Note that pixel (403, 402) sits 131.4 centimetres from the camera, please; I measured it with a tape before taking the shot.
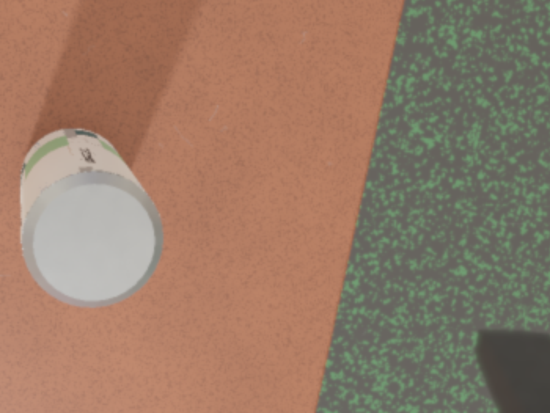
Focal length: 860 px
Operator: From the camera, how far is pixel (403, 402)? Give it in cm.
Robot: 131.4
